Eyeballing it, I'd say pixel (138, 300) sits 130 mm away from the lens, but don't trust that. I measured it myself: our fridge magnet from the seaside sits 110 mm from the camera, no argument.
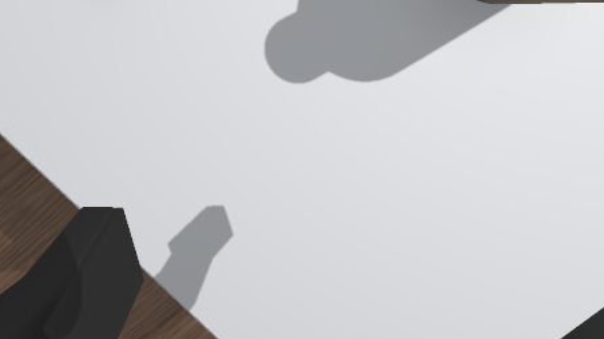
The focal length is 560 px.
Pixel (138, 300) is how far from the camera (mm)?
Roughly 1167 mm.

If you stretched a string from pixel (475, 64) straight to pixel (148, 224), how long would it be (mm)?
Roughly 201 mm.

